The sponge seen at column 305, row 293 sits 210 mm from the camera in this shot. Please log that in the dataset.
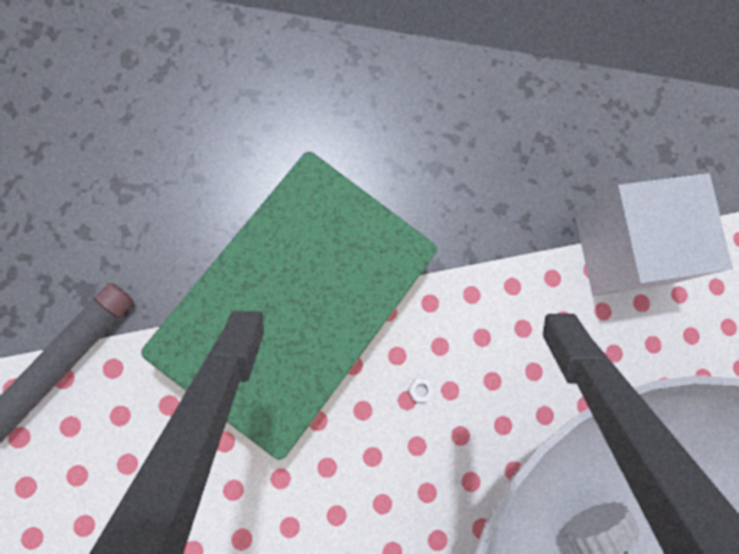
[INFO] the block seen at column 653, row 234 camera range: 212 mm
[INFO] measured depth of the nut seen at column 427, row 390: 228 mm
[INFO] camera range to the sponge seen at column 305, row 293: 210 mm
